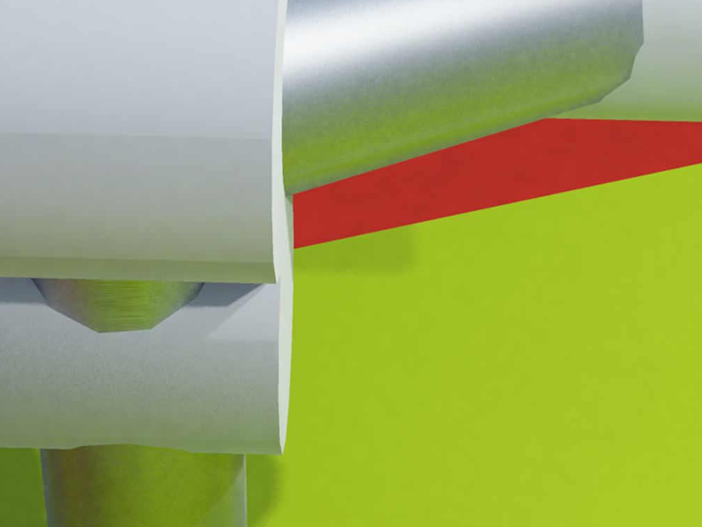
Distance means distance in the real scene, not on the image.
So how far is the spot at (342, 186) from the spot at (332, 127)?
Approx. 184.5cm
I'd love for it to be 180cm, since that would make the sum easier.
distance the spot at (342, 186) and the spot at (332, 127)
Approx. 184.5cm
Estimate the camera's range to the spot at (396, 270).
Approx. 99.3cm
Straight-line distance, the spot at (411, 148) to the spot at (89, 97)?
Approx. 14.5cm
